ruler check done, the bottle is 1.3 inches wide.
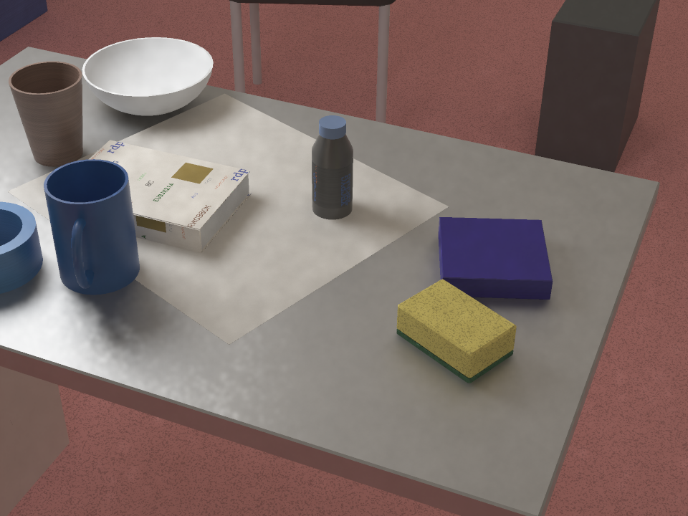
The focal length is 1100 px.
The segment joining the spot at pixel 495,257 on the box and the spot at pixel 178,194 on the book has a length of 10.4 inches.
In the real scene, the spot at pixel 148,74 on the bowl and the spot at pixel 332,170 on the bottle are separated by 12.1 inches, point to point.
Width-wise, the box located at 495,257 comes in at 3.3 inches.
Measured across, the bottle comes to 1.3 inches.
